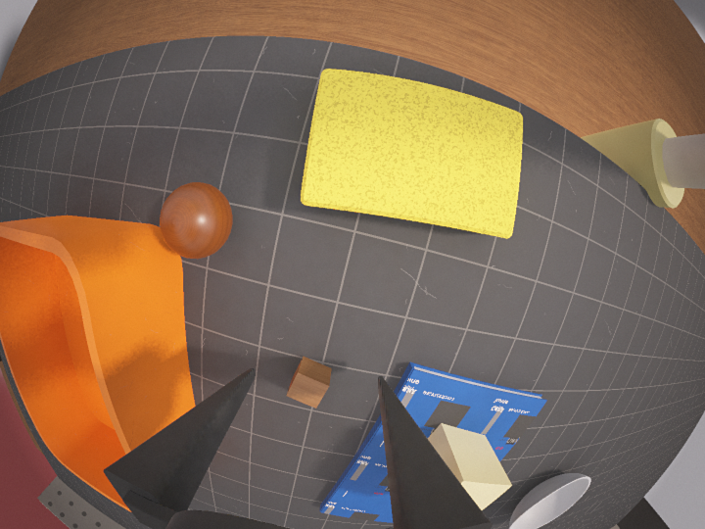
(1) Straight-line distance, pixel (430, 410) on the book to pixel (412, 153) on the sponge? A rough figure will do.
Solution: 17 centimetres
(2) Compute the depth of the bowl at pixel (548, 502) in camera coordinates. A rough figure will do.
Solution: 22 centimetres
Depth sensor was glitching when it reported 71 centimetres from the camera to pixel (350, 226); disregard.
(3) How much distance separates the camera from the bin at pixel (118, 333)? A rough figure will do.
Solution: 10 centimetres
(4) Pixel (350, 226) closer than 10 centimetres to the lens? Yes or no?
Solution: no
